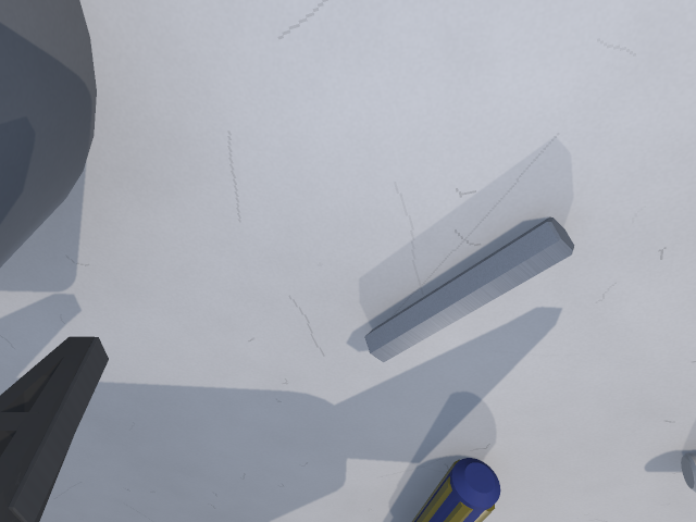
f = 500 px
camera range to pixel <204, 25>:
84 millimetres
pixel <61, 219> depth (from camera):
116 millimetres
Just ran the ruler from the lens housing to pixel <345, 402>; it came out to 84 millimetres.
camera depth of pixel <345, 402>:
84 millimetres
